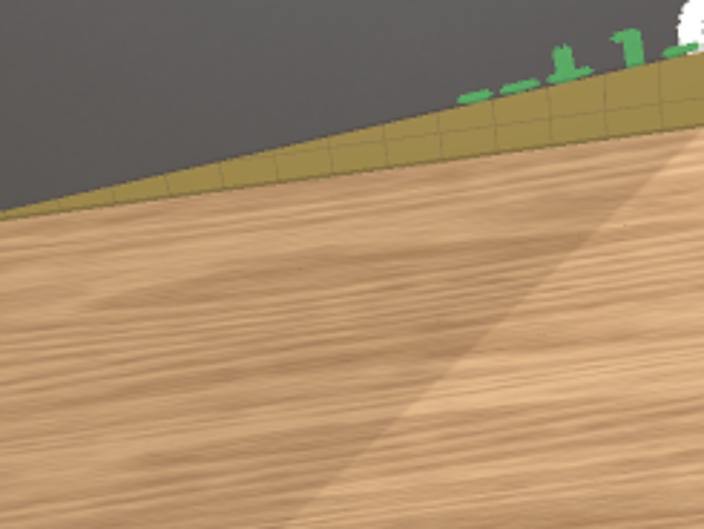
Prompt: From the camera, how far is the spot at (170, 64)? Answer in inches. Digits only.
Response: 5

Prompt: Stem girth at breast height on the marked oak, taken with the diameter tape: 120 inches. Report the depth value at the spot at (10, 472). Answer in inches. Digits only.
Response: 42.8

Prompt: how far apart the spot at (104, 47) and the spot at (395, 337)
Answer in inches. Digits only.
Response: 35.6

